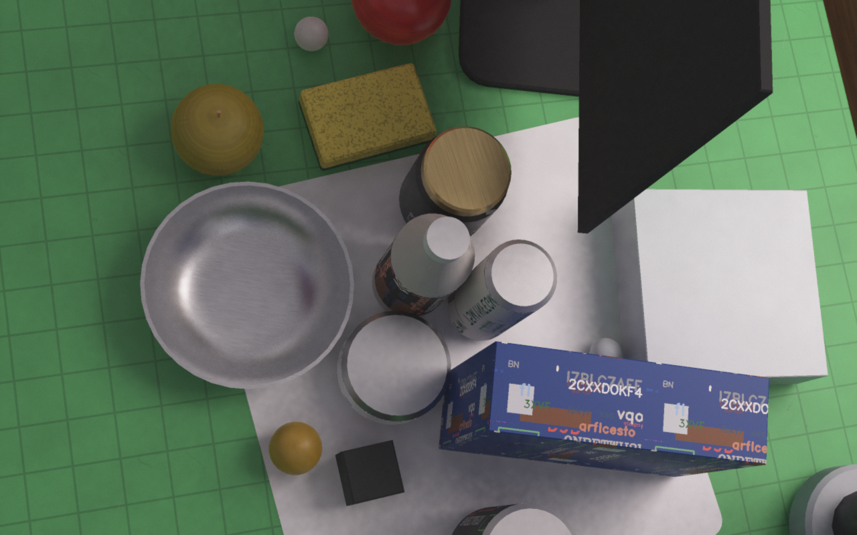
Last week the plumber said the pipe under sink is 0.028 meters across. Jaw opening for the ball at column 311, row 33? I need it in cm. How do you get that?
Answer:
Depth ~ 100.1 cm
Edges: (294, 34), (328, 34)
Span in pixels = 328 - 294 = 34 px
Focal length ~ 1250 px
Physical span = depth * span in pixels / focal length = 100.1 * 34 / 1250 = 2.7 cm
